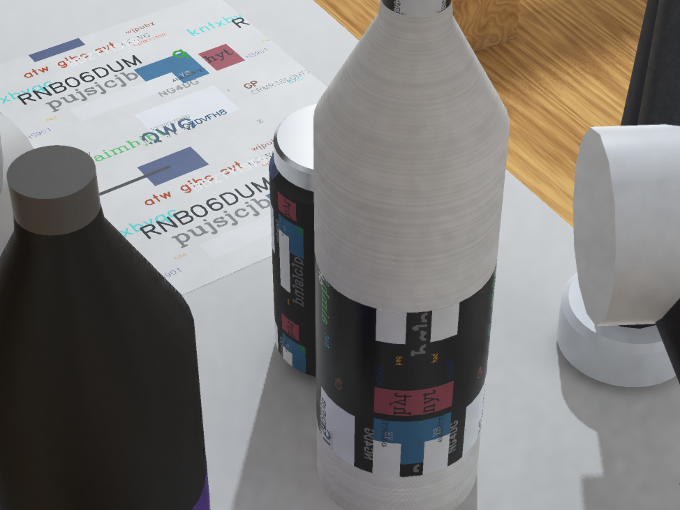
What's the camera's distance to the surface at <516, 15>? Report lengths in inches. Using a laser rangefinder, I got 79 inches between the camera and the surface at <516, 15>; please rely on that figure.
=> 79
